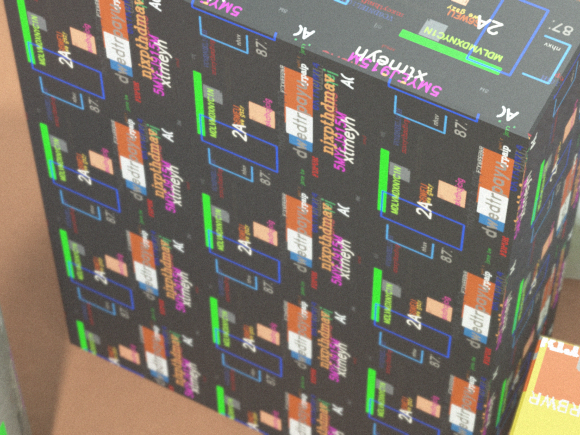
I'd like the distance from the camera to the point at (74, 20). About 0.478 metres
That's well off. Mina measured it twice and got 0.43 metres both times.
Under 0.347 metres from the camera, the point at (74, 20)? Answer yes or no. No
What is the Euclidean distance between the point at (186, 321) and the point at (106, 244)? About 0.032 metres
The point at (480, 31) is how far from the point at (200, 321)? About 0.148 metres
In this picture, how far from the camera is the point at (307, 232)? About 0.45 metres
